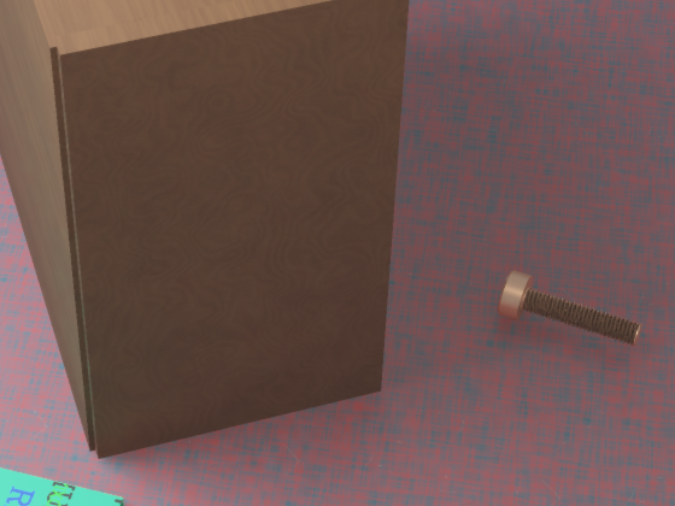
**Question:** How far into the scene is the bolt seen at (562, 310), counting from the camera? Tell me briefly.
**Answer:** I'd say 128 centimeters.

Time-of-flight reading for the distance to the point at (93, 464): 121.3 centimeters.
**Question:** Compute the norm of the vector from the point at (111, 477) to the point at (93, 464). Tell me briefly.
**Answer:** It comes to 1.5 centimeters.

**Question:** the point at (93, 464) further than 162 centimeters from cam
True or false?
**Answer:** false

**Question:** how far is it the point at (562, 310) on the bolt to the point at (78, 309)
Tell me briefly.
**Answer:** 32.8 centimeters

